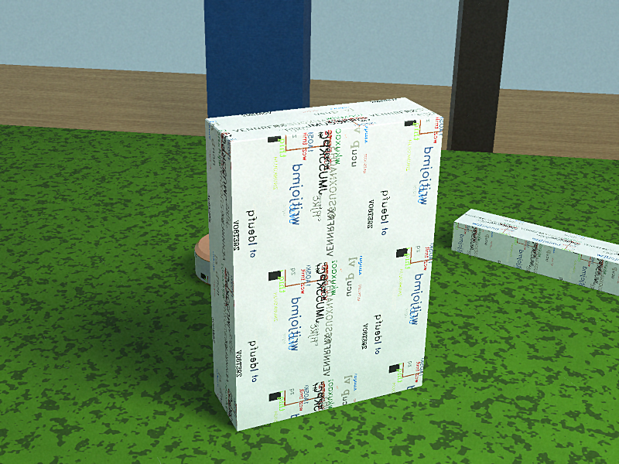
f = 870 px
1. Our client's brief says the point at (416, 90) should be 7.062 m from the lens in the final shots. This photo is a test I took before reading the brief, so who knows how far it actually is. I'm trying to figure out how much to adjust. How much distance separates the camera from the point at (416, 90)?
5.246 m.
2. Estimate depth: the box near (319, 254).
0.646 m.
